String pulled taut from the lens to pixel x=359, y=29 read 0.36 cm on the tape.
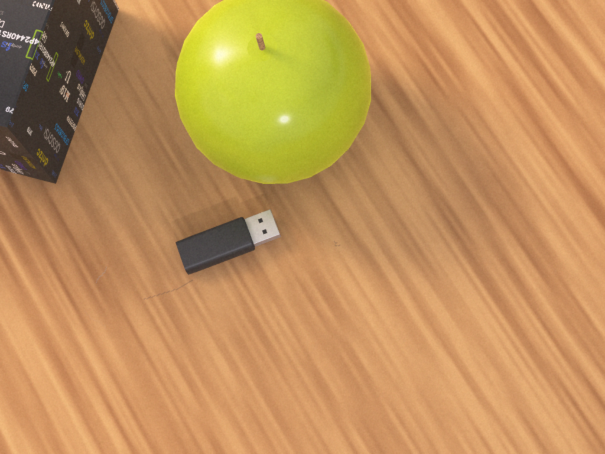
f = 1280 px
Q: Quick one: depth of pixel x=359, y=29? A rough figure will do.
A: It looks closer to 57 cm, so I'd double-check that 0.36 cm.
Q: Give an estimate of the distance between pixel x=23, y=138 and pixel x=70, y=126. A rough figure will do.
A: 5 cm
